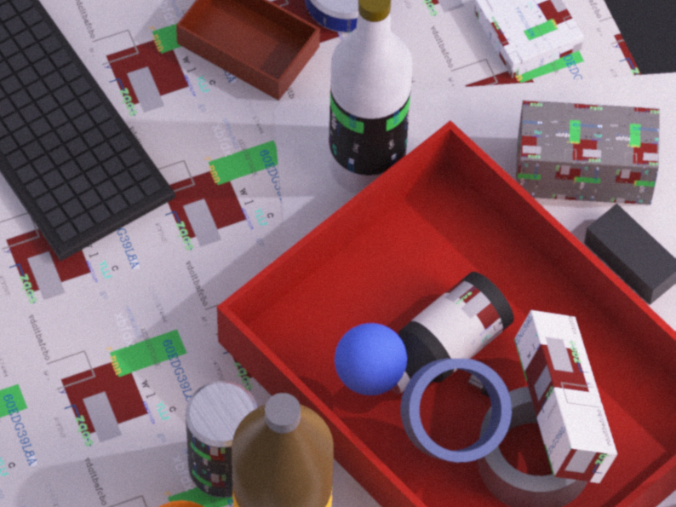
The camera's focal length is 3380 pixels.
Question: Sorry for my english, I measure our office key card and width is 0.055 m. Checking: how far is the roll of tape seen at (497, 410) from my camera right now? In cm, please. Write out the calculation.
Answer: Real span ~ 10.0 cm
Endpoints: (401, 409), (511, 409)
Apparent span = 511 - 401 = 110 px
Depth = focal length * real span / apparent span = 3380 * 10.0 / 110 = 307.3 cm
